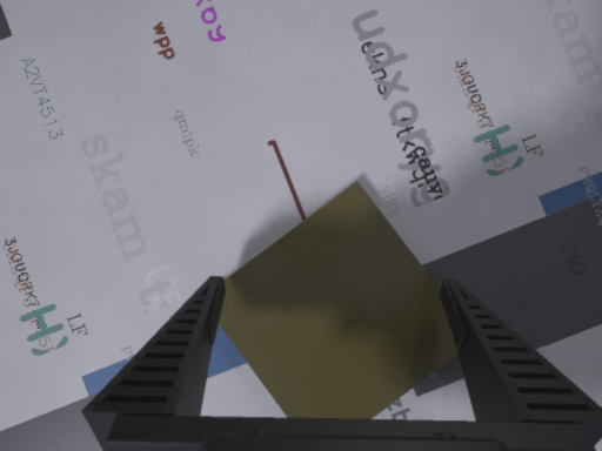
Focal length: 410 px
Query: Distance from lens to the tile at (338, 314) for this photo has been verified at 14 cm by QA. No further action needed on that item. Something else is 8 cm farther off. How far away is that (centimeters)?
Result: 22 cm.
